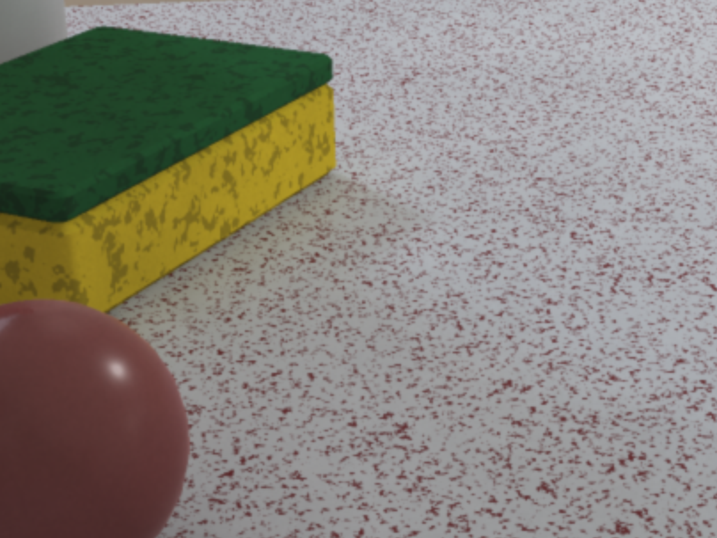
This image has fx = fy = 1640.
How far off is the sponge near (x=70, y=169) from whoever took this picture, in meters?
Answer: 0.304 m.
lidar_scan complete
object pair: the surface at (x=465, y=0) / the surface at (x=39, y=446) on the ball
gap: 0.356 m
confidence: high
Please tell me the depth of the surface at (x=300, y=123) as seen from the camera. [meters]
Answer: 0.364 m.
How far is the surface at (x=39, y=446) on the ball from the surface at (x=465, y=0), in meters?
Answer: 0.356 m.
